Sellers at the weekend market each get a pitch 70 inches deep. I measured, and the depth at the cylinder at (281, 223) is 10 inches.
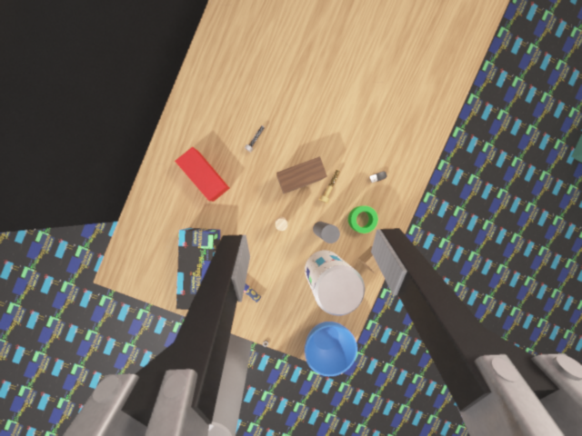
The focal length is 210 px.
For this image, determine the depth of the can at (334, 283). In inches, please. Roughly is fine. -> 9 inches
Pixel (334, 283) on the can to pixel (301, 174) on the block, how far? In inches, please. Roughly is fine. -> 5 inches
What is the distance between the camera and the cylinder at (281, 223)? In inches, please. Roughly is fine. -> 10 inches
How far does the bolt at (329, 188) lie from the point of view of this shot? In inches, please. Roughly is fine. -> 11 inches
